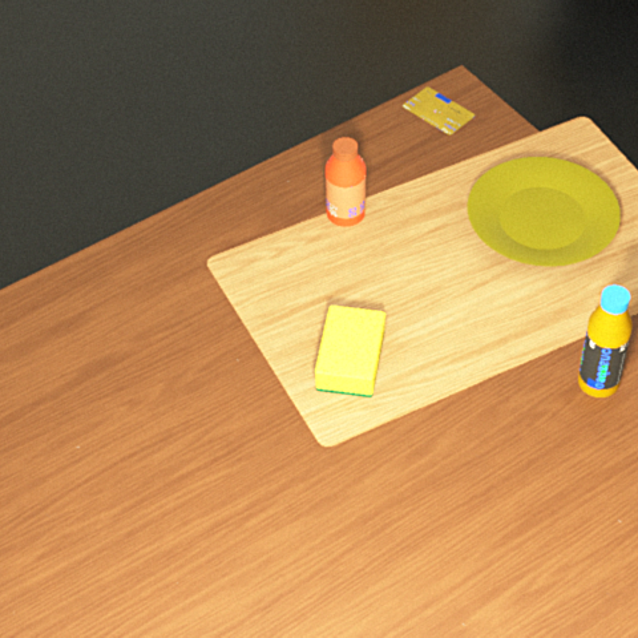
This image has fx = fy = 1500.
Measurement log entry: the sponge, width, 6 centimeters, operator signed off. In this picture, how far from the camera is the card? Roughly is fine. 181 centimeters
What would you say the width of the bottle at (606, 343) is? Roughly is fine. 4 centimeters
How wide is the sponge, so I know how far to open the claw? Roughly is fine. 6 centimeters
